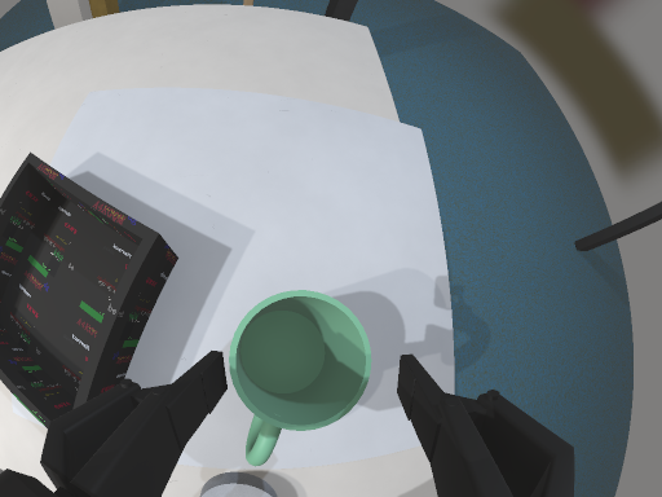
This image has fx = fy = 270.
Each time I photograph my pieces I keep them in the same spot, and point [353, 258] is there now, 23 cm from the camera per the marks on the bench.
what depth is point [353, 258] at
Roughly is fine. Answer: 23 cm
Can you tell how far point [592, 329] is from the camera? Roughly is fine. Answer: 154 cm
